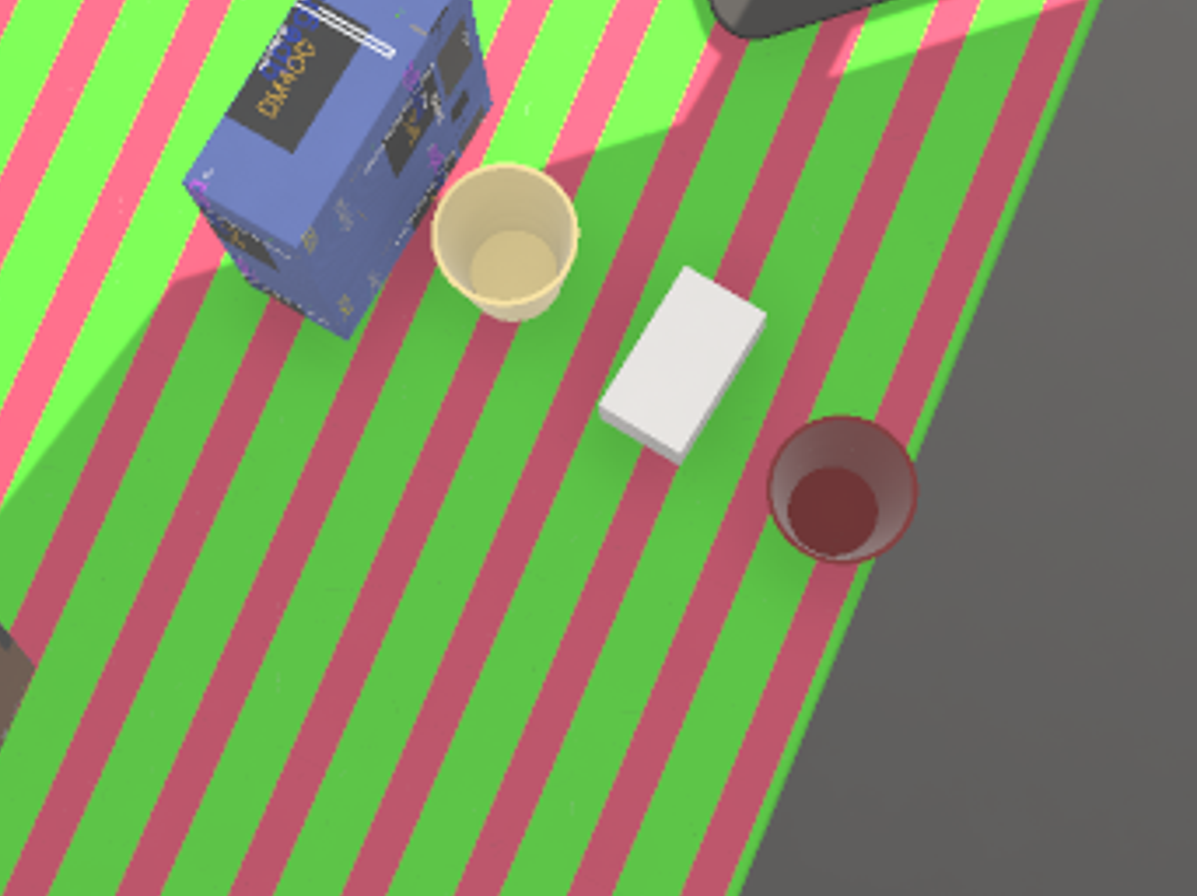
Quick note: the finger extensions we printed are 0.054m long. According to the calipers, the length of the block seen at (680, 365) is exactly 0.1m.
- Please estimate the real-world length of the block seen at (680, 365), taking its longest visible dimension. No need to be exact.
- 0.1m.
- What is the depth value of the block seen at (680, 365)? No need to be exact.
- Around 1.5m.
